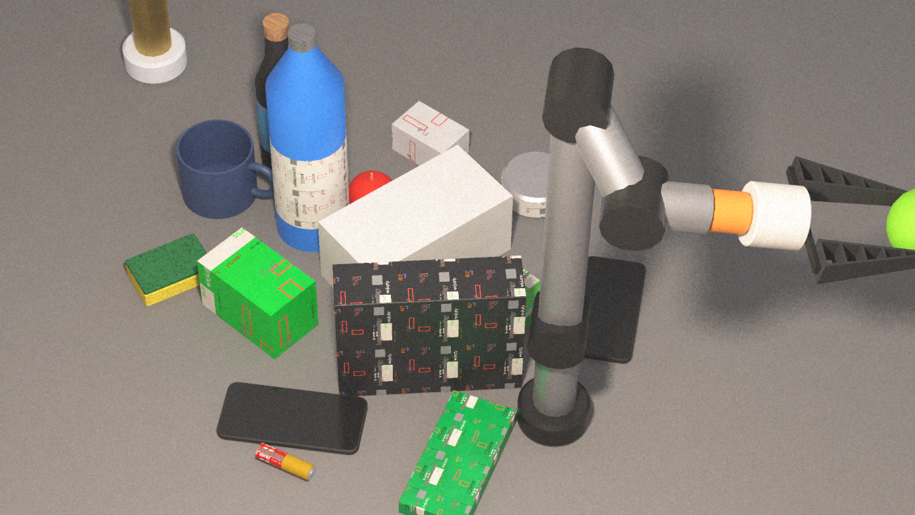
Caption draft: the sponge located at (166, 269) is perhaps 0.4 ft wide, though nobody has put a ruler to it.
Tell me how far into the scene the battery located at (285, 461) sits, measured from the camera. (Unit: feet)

7.5 ft

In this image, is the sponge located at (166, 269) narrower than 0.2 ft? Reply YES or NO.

NO

